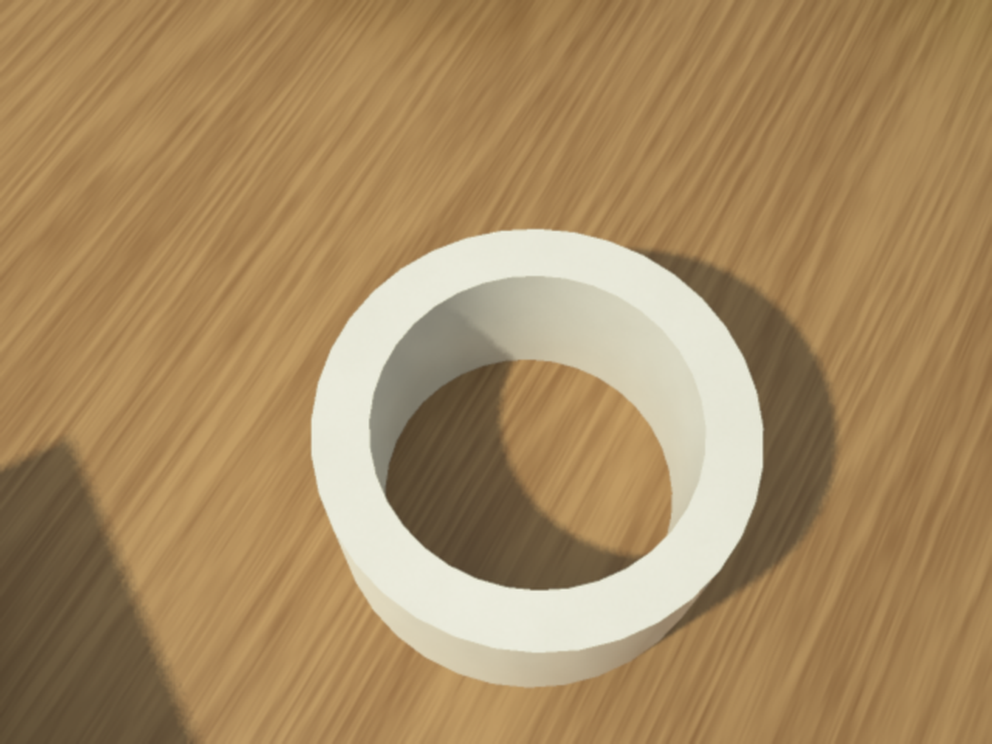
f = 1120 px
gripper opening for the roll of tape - 10.1 cm
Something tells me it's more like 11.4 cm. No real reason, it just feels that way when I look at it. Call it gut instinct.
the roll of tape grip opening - 10.1 cm
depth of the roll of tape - 28.9 cm
